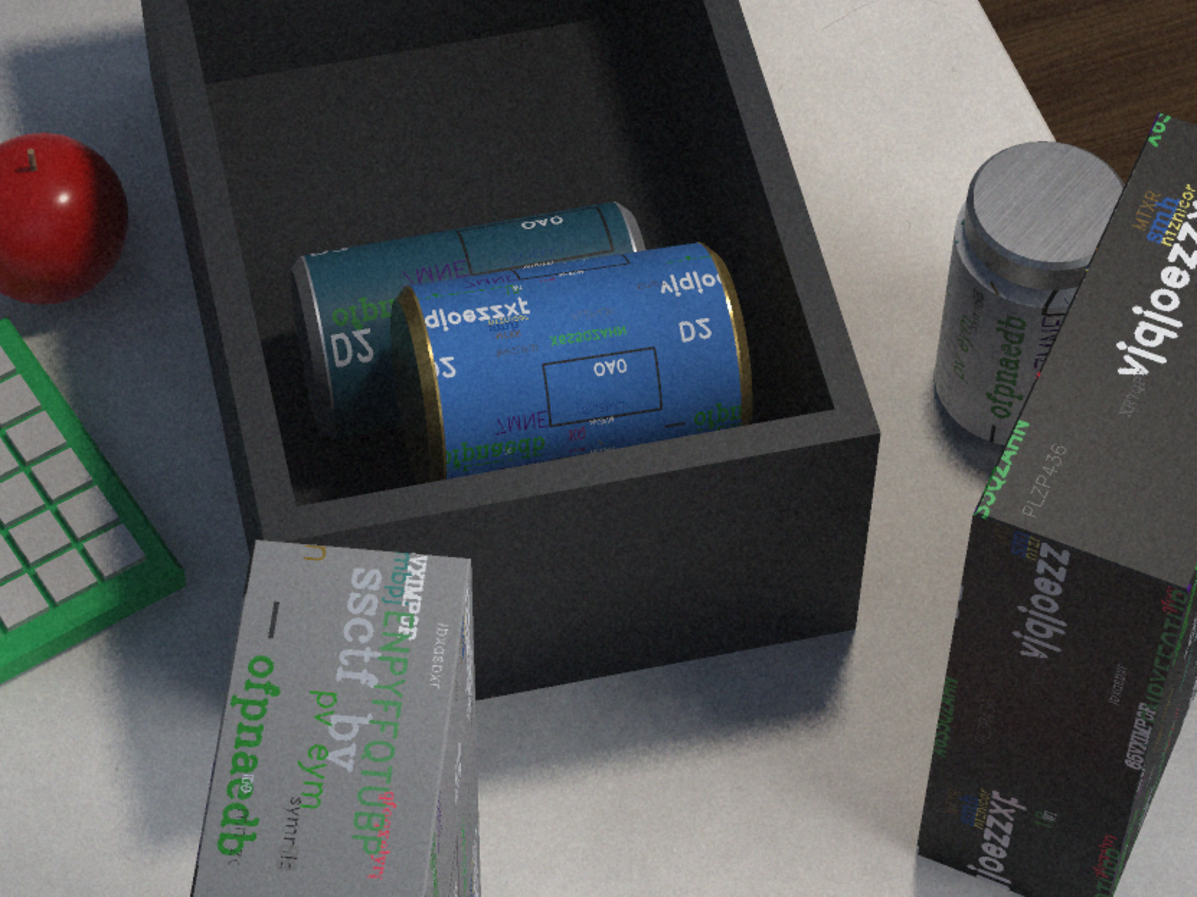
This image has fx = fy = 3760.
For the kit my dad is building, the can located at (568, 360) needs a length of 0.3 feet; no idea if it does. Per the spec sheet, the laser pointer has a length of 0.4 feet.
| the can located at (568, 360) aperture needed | 0.2 feet |
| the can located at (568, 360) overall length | 0.4 feet |
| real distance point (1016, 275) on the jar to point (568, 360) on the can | 0.5 feet |
